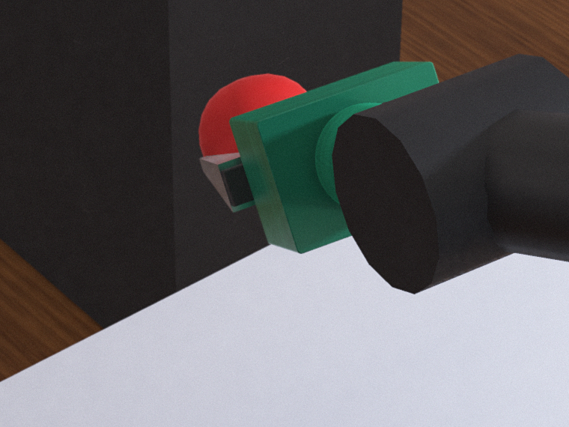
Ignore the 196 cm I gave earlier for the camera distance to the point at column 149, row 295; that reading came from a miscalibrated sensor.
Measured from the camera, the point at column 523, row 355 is 129 cm away.
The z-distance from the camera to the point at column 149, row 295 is 239 cm.
